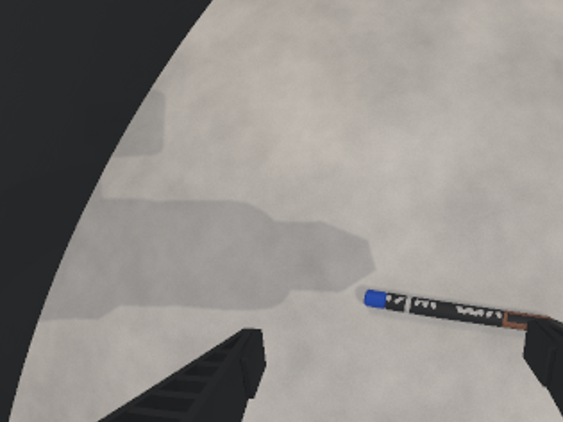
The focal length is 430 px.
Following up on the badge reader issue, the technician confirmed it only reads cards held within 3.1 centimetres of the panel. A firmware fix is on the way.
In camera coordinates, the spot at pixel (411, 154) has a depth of 23 centimetres.
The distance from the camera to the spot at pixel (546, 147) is 21 centimetres.
